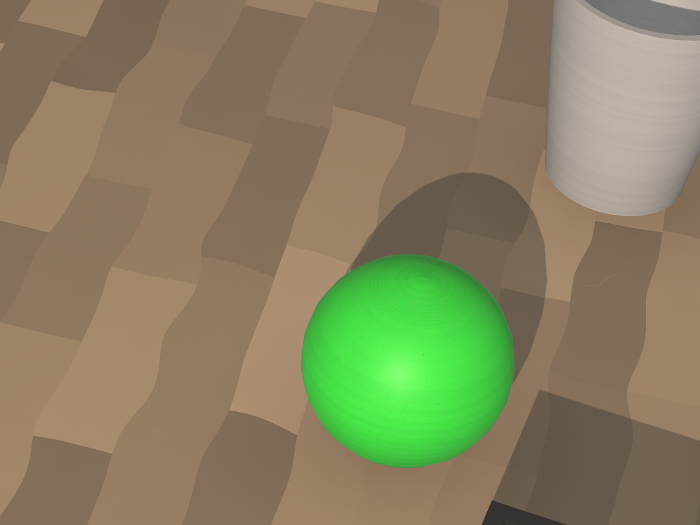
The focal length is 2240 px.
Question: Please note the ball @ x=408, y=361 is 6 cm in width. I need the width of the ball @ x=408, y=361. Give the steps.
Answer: True size = 6.0 cm, as given
There's nothing to calculate: the width is 6.0 cm.
